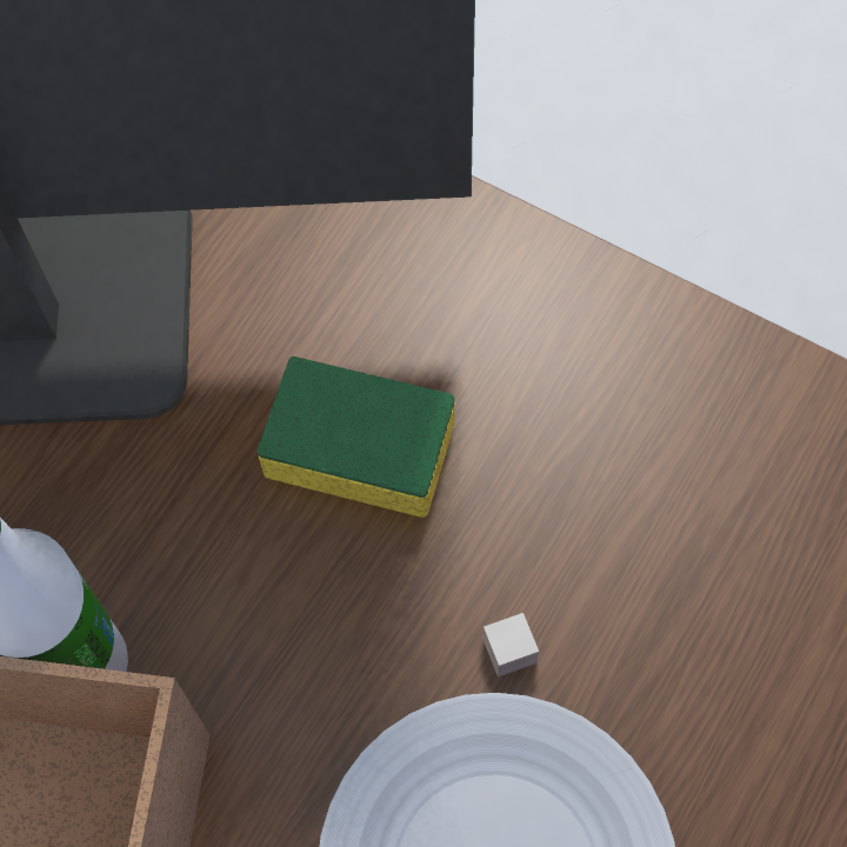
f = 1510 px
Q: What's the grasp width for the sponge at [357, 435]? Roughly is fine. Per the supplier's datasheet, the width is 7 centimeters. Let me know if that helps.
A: 7 centimeters
